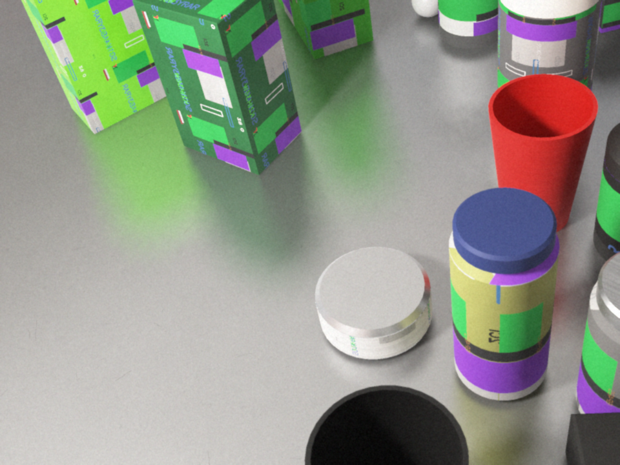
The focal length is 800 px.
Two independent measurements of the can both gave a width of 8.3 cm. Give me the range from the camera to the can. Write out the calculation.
True size = 8.3 cm (from the question)
Endpoints: (316, 303), (431, 303)
Size in the image = 431 - 316 = 115 px
Distance = focal length · true size / size in the image = 800 · 8.3 / 115 = 57.7 cm
